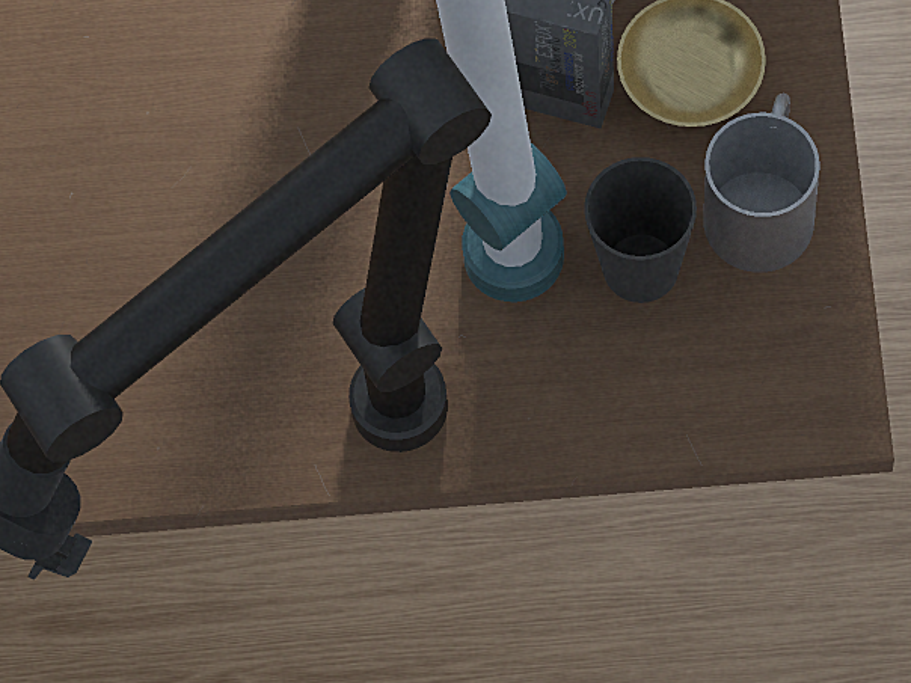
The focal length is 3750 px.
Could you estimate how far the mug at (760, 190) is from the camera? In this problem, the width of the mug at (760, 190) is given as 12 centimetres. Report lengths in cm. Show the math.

True size ≈ 12.0 cm (from the question)
Edges: (704, 181), (816, 184)
Apparent size = √((816 - 704)² + (184 - 181)²) = 112 px
Distance from the camera = focal length · true size / apparent size = 3750 · 12.0 / 112 = 401.8 cm
